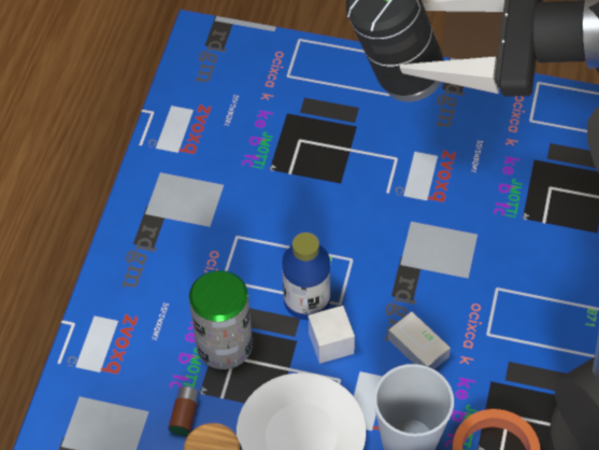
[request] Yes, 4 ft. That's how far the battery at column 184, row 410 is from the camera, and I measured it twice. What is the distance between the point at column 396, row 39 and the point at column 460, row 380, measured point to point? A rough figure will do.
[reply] About 1 ft.
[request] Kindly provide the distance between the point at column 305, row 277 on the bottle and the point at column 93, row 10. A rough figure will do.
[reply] About 3 ft.
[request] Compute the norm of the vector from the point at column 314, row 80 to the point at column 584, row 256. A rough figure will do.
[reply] About 1 ft.
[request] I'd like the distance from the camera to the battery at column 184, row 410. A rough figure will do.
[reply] 4 ft.
